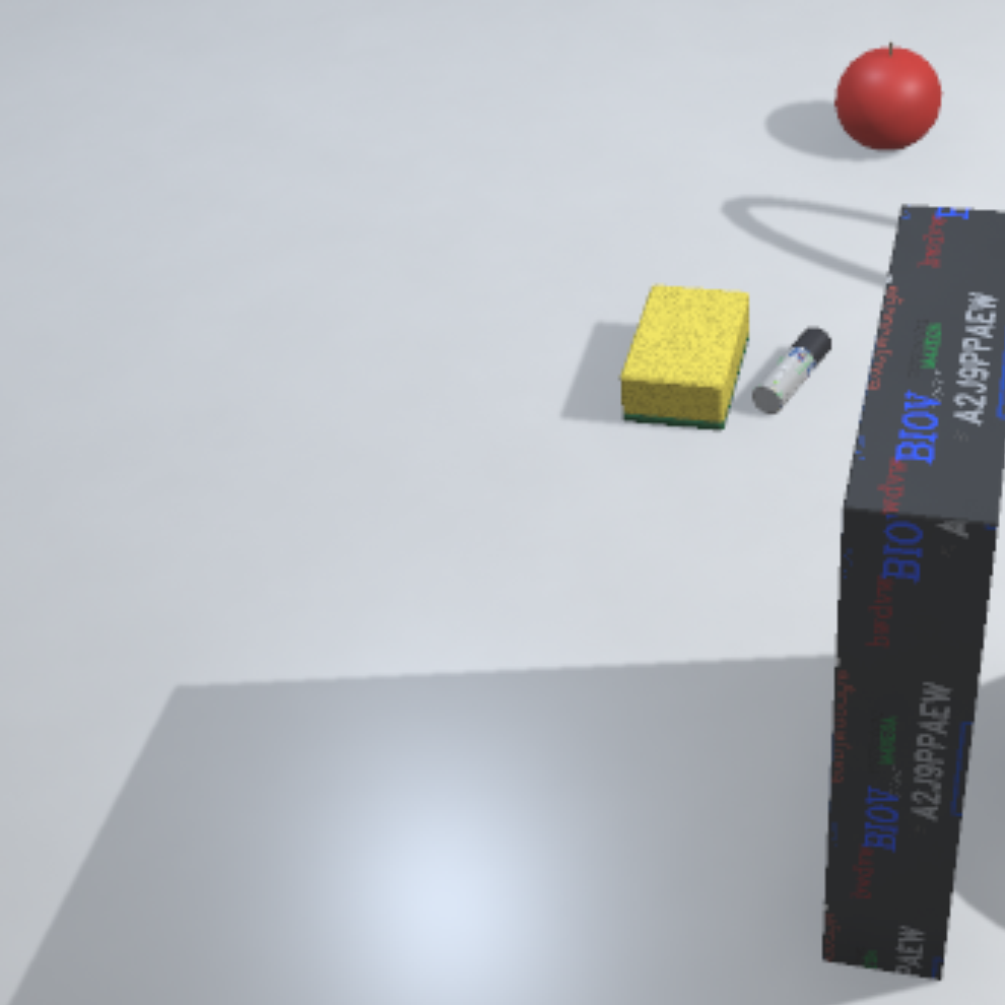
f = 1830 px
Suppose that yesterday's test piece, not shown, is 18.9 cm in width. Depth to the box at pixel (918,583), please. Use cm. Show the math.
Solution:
Actual size ≈ 5.4 cm
Edge pixels: (840, 579), (988, 597)
Size in the image = √((988 - 840)² + (597 - 579)²) = 149 px
Distance = focal length · actual size / size in the image = 1830 · 5.4 / 149 = 66.3 cm
